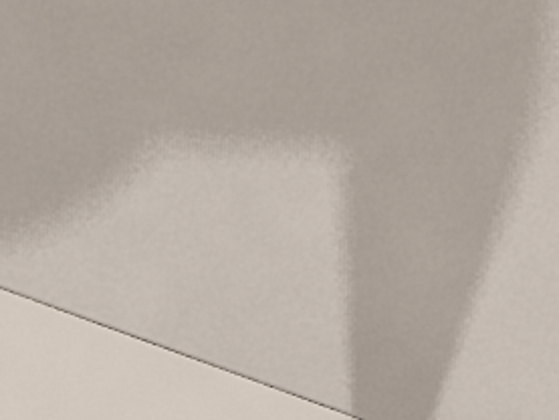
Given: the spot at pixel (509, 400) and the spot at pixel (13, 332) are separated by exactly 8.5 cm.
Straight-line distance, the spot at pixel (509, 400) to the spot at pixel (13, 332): 8.5 cm.
